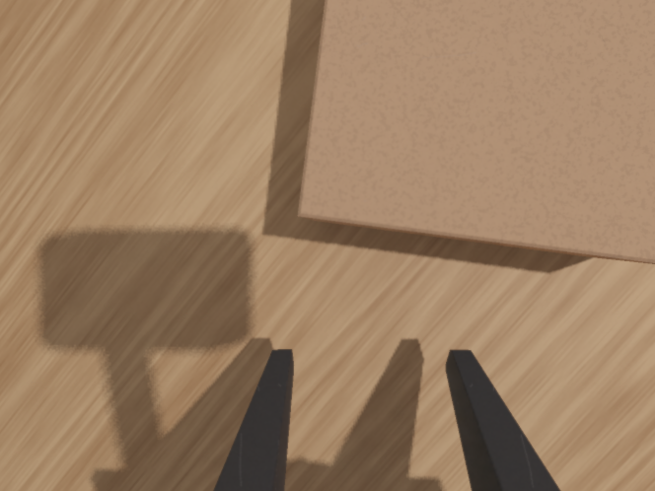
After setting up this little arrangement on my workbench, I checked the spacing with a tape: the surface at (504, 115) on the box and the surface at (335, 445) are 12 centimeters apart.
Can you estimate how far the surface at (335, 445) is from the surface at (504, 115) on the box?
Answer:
12 centimeters.
